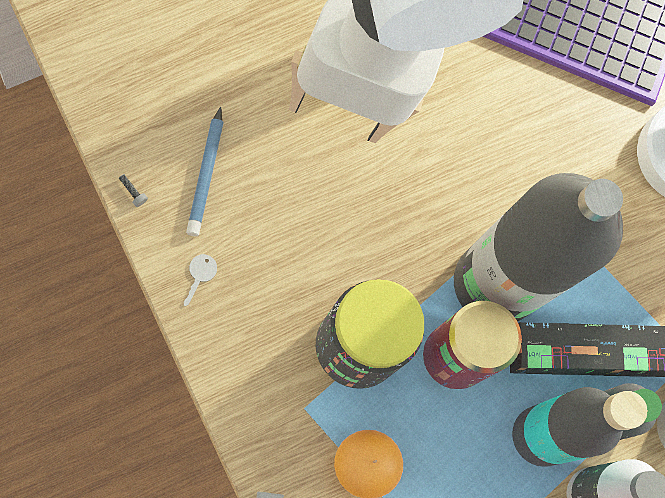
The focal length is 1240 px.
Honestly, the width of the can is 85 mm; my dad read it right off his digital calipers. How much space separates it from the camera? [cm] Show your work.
Real size = 8.5 cm, as given
Opposite edges: (452, 316), (491, 375)
Apparent size = √((491 − 452)² + (375 − 316)²) = 71 px
Distance from the camera = focal length × real size ÷ apparent size = 1240 × 8.5 ÷ 71 = 148.5 cm
